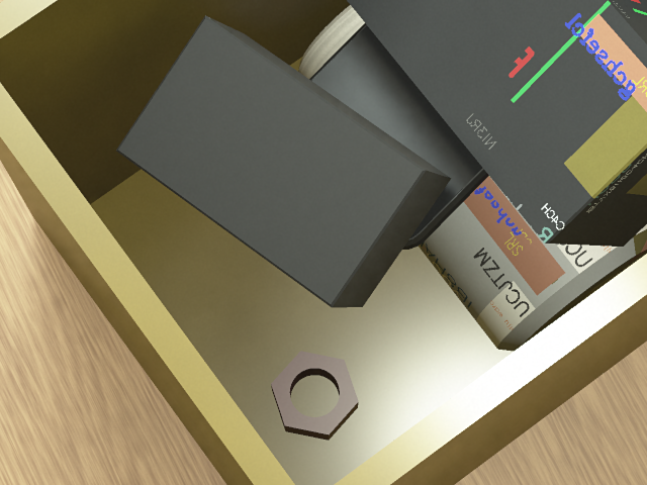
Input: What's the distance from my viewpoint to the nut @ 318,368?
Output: 79.6 centimeters
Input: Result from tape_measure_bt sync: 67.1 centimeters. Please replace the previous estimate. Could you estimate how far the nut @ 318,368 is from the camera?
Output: 67.1 centimeters
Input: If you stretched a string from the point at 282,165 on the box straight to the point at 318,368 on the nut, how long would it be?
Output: 14.3 centimeters
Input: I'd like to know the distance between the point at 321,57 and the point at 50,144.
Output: 10.1 centimeters
